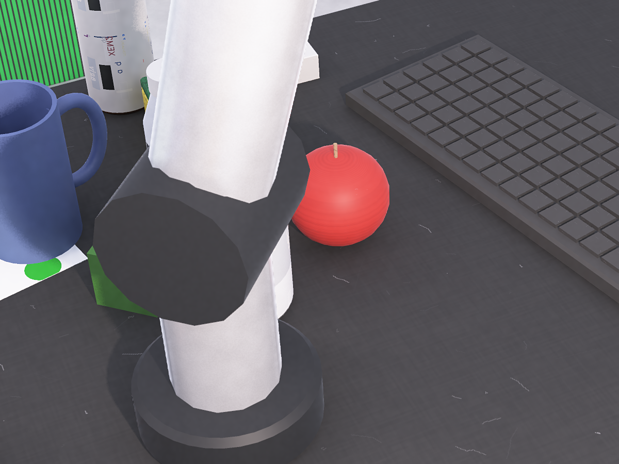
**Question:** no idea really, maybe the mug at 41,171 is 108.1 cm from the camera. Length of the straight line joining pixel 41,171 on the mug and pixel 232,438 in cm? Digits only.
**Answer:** 23.9

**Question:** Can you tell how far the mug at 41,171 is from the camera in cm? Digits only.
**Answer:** 85.9

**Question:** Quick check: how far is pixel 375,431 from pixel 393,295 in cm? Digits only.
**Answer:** 11.6

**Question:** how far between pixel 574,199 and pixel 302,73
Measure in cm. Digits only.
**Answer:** 25.5

